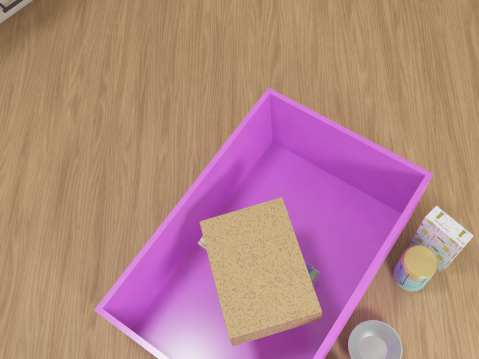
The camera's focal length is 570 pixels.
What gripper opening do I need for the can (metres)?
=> 0.07 m.
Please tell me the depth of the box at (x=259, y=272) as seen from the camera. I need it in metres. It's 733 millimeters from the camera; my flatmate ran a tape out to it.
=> 0.733 m.
